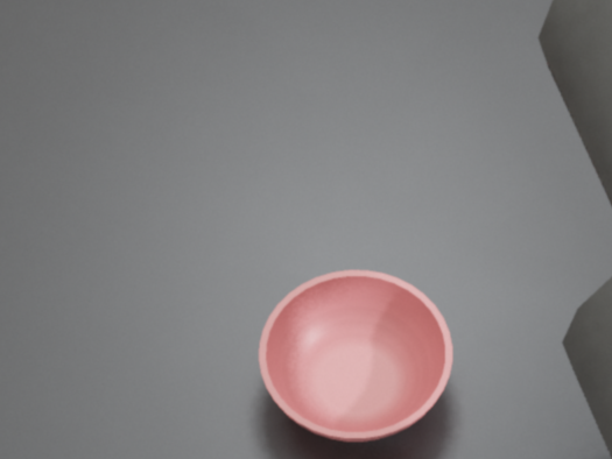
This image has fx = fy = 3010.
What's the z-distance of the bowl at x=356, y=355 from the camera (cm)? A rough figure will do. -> 141
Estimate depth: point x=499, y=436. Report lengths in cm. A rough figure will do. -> 139
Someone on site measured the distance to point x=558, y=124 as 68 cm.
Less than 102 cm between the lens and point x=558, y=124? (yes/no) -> Yes.
